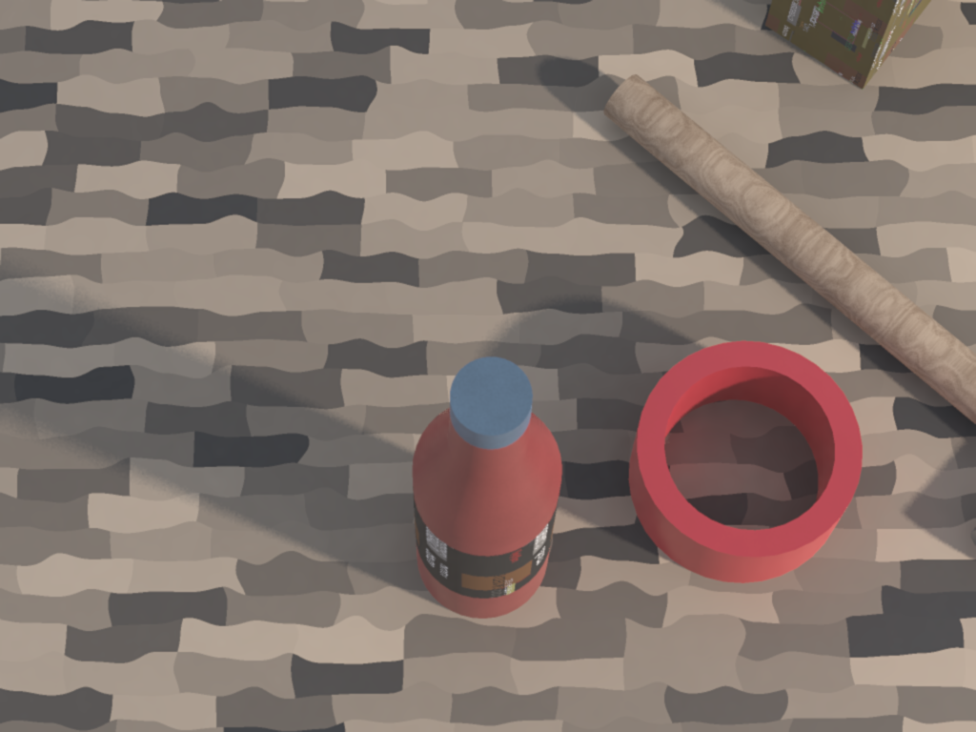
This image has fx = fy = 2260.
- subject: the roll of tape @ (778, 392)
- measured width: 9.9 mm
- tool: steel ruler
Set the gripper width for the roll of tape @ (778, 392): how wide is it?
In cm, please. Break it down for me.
9.9 mm can't be right, so I'll go by the picture.
Distance from the camera ≈ 100.1 cm
Edge pixels: (646, 401), (838, 521)
Span in pixels = √((838 - 646)² + (521 - 401)²) = 226 px
Actual span = distance from the camera × span in pixels / focal length = 100.1 × 226 / 2260 = 10.0 cm
